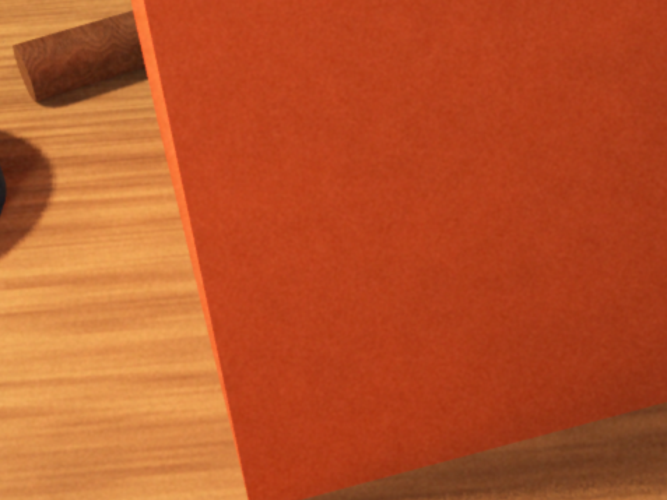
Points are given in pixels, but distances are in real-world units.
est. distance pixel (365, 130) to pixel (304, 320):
2 inches
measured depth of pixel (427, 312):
8 inches
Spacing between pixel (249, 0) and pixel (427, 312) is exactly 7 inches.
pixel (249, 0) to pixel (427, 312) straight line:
7 inches
